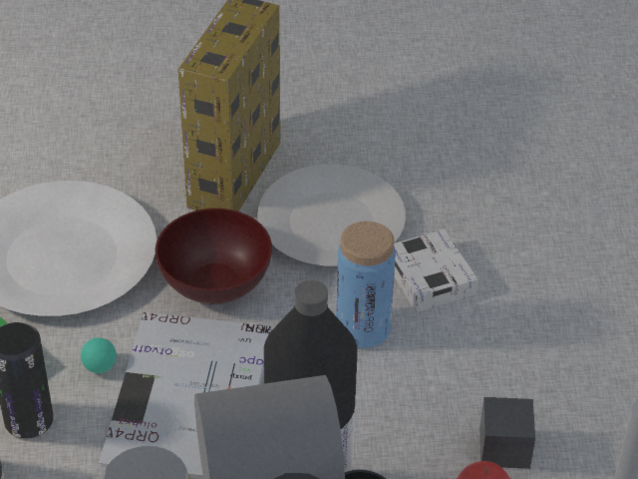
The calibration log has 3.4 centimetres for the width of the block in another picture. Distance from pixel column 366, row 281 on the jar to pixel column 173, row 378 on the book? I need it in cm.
Approx. 23.9 cm

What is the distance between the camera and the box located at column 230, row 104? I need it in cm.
Approx. 180.1 cm

